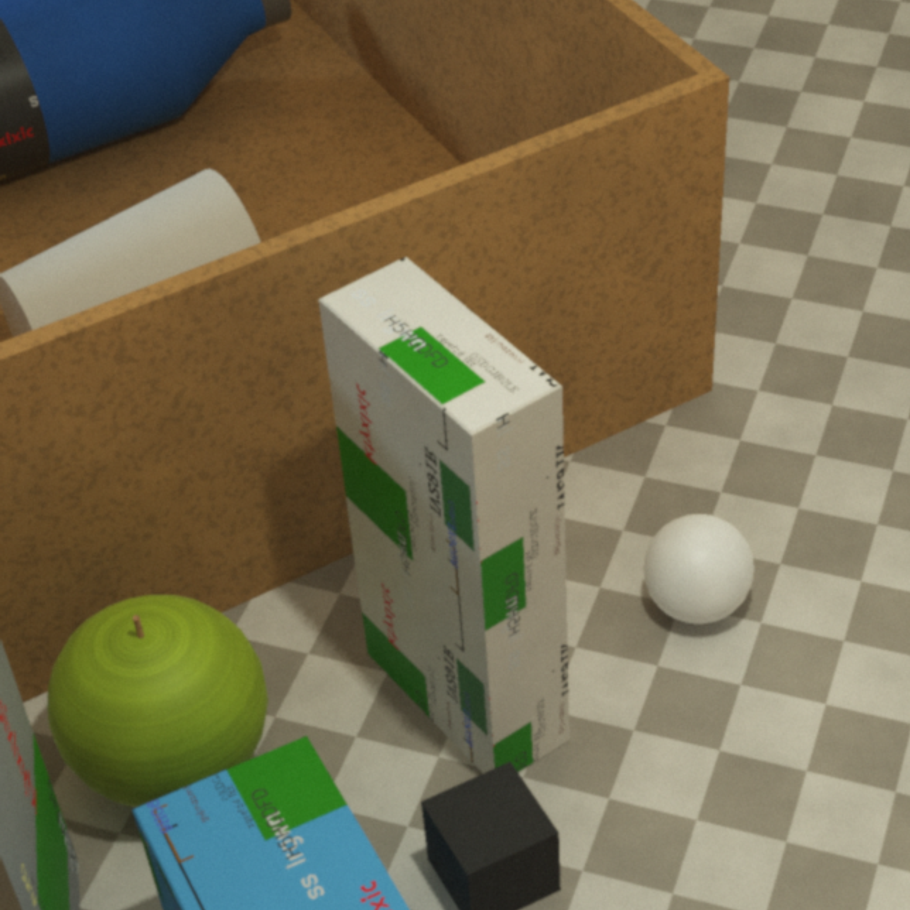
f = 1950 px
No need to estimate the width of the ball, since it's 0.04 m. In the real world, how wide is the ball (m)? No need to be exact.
0.04 m
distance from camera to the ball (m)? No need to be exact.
0.72 m
